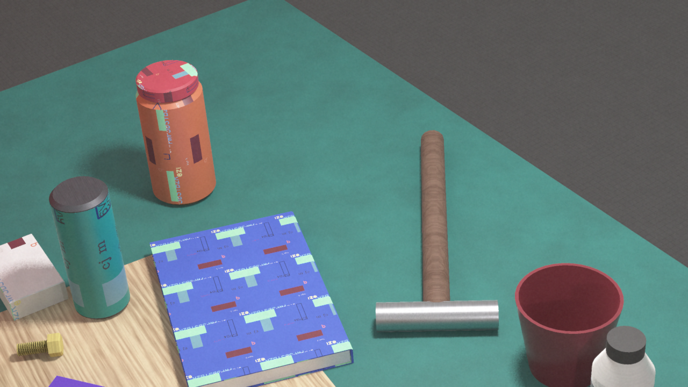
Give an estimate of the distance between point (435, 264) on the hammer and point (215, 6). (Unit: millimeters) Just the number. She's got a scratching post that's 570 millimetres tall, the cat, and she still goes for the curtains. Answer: 2432
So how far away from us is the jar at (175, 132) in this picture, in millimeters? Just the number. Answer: 1306
